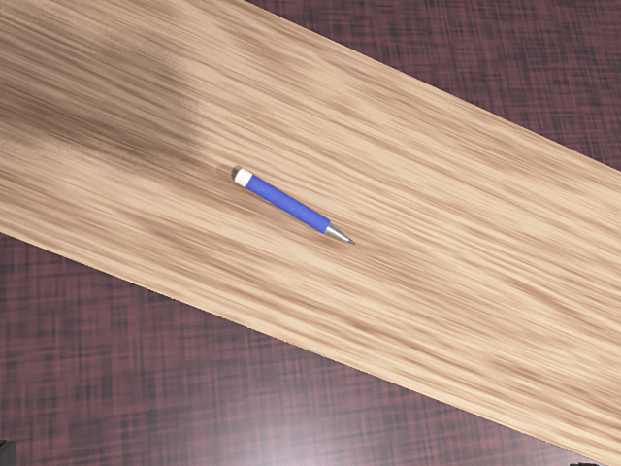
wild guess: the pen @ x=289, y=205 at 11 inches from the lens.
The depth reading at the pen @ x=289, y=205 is 14 inches.
